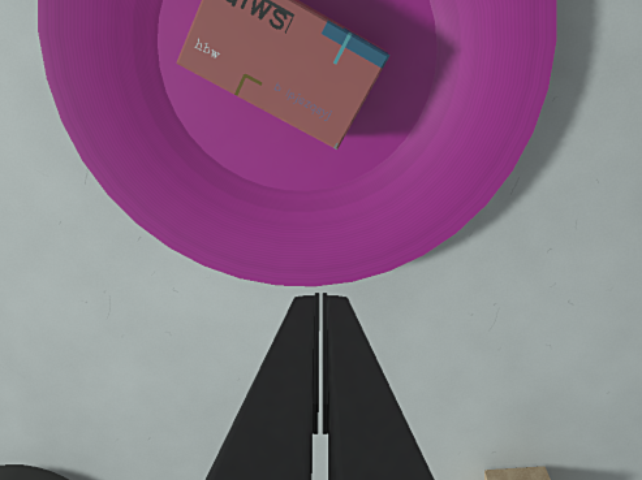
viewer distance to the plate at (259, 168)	9.2in
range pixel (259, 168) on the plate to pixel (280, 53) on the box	2.2in
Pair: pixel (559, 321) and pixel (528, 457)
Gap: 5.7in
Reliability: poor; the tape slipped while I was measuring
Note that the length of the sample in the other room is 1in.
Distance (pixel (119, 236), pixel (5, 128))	2.6in
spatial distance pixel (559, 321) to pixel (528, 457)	3.4in
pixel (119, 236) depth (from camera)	10in
